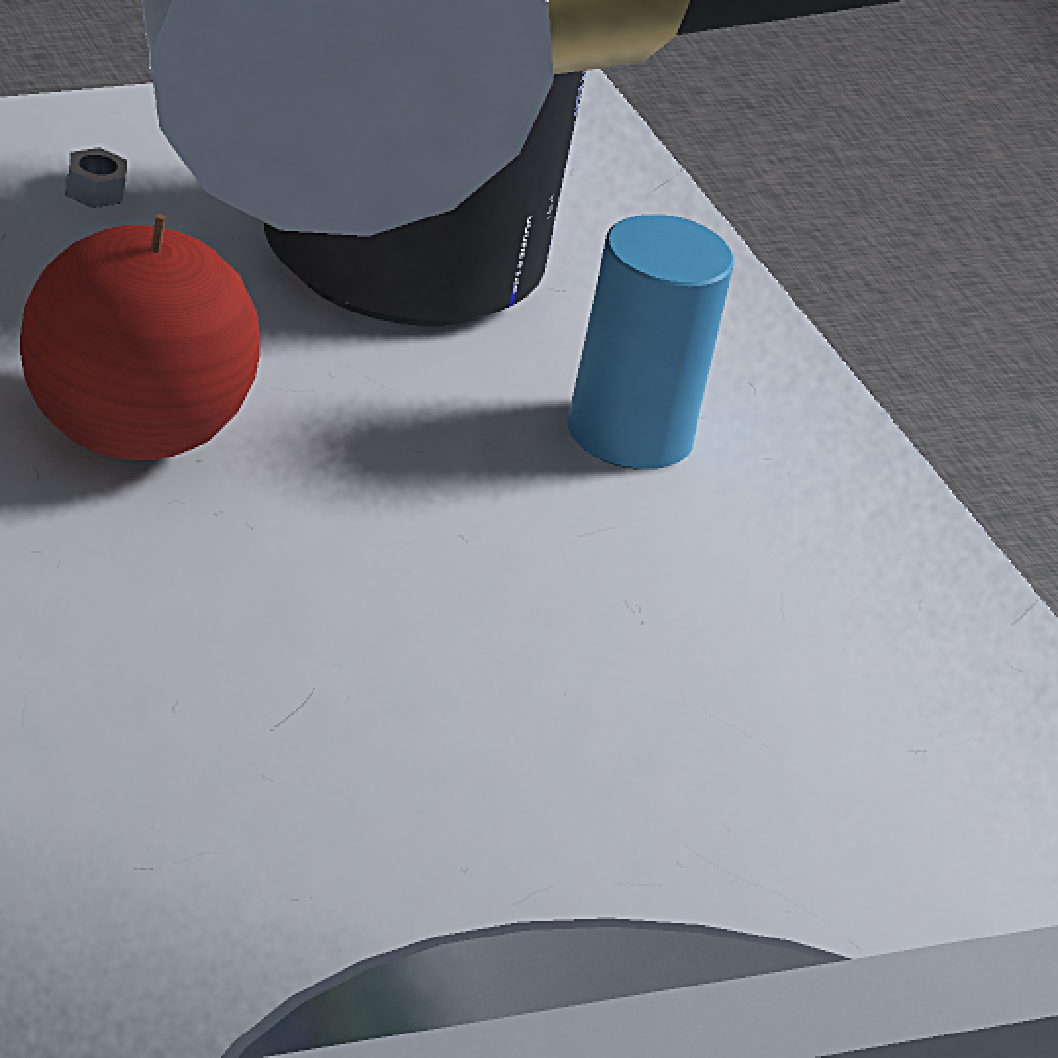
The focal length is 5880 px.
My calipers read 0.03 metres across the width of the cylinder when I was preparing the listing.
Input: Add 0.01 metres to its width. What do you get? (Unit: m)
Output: Going by the figure you gave, it's 0.04 metres.
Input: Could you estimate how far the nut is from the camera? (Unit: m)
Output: The camera is 1.46 metres from the nut.
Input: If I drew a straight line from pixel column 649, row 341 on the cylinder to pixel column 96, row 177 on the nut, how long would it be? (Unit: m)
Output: Straight line: 0.16 metres.
